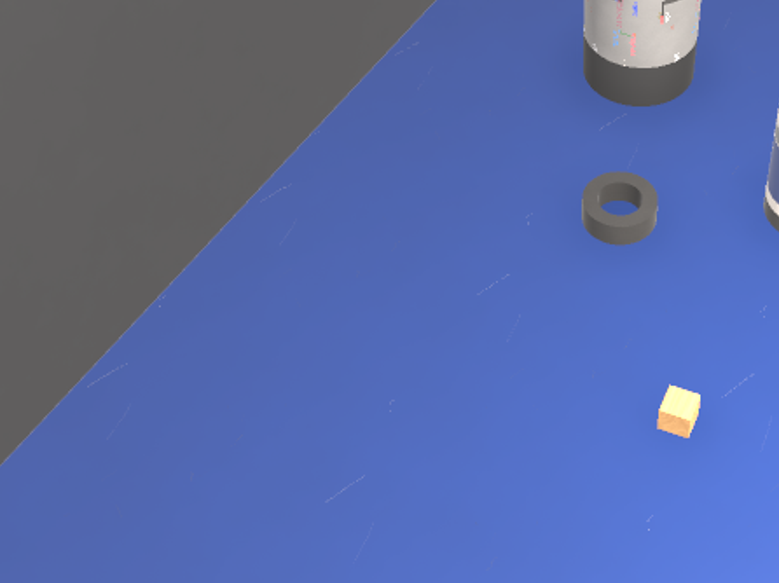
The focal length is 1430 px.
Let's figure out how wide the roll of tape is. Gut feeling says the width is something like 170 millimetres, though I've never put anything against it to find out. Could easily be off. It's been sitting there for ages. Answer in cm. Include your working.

Depth ≈ 100.1 cm
Opposite edges: (582, 207), (655, 207)
Span in the image = 655 - 582 = 73 px
Actual span = depth × span in the image / focal length = 100.1 × 73 / 1430 = 5.1 cm
